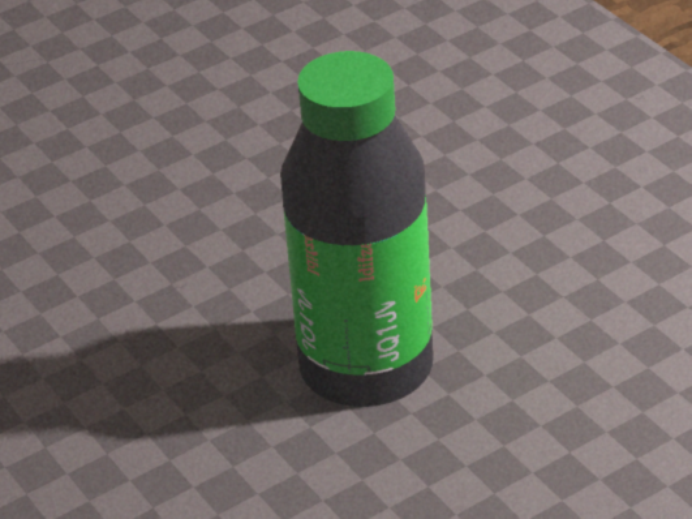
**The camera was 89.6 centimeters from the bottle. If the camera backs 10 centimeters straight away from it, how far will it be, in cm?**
99.6 centimeters

